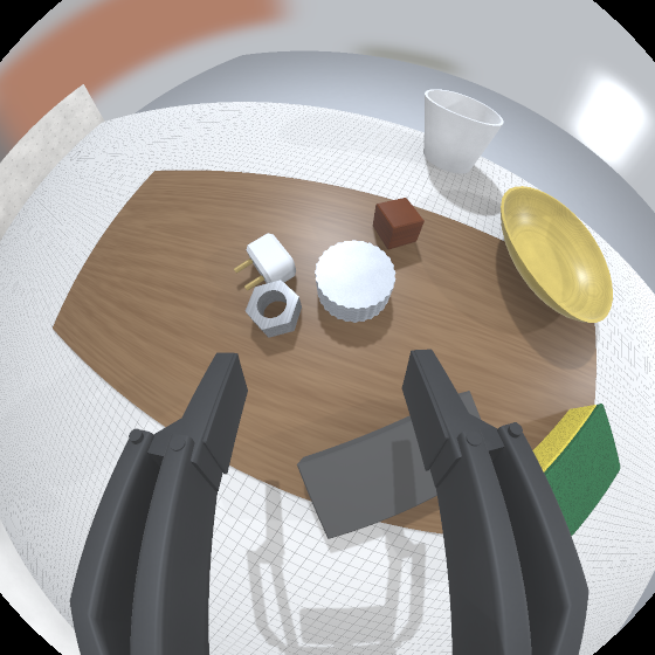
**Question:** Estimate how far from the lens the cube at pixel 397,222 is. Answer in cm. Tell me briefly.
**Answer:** About 17.5cm.

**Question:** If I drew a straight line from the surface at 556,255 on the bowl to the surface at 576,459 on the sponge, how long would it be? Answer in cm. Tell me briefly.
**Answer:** They're about 20.1cm apart.

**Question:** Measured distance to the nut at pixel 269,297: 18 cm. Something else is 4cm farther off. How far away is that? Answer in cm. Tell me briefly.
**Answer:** That comes to 22cm.

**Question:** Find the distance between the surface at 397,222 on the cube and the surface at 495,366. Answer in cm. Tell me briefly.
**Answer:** It comes to 12.8cm.

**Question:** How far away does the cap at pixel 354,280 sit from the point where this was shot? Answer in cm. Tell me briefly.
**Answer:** 16.5cm.

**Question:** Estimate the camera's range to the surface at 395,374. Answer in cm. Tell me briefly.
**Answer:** Depth: 16.7cm.

